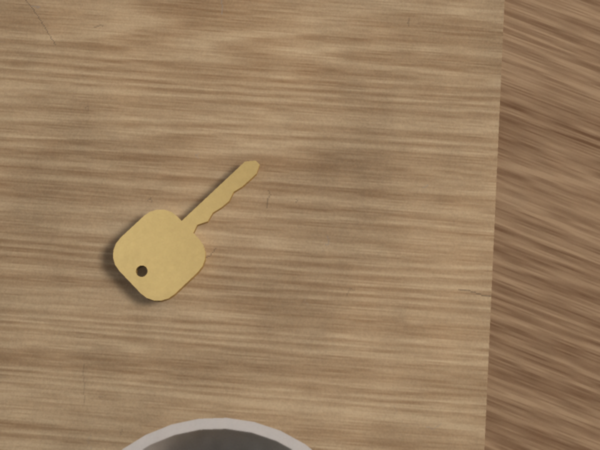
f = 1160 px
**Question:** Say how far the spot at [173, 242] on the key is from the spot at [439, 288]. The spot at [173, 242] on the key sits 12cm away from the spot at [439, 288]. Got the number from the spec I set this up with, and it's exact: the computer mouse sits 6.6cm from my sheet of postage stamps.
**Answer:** 12cm.

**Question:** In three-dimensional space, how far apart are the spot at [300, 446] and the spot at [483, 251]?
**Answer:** 15.2cm.

